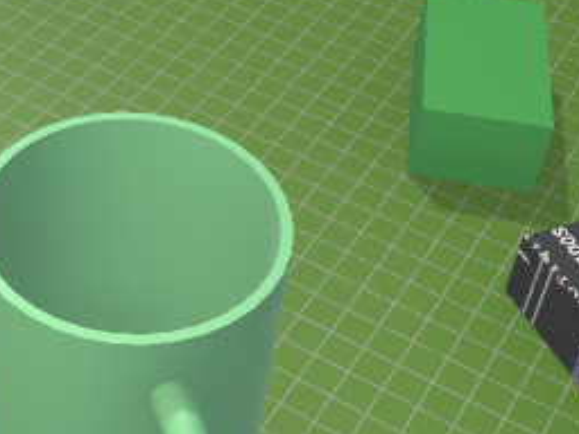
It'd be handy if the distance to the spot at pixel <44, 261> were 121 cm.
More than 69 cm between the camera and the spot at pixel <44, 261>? No.
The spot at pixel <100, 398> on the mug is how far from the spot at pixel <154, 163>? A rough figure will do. Estimated: 8 cm.
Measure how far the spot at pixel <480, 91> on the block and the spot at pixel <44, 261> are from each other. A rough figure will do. It comes to 20 cm.
